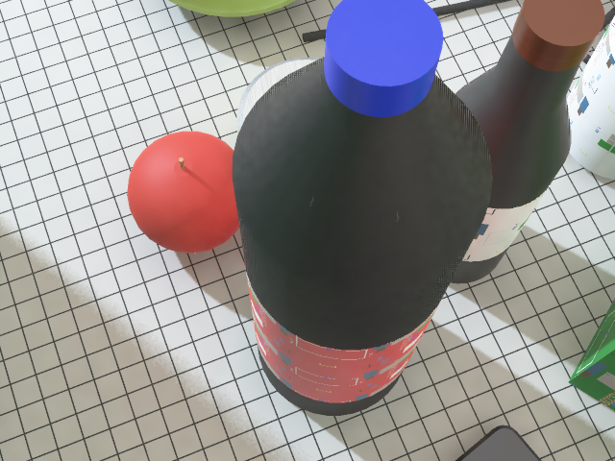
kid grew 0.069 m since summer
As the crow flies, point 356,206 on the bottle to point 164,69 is 0.351 m.
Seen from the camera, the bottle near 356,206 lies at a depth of 0.261 m.
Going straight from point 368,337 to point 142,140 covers 0.274 m.
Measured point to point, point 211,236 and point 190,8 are 0.162 m apart.
